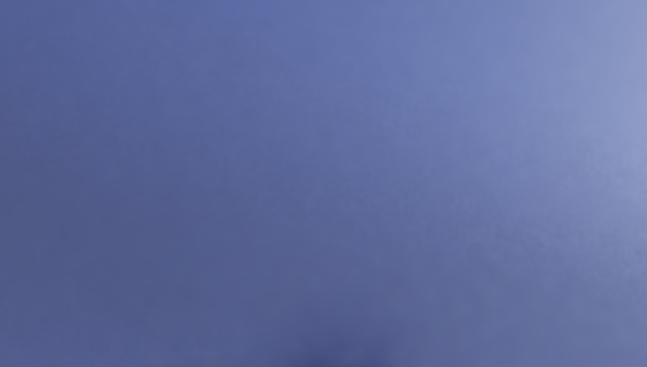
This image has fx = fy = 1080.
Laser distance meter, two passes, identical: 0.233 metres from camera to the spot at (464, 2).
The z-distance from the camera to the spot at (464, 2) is 0.233 metres.
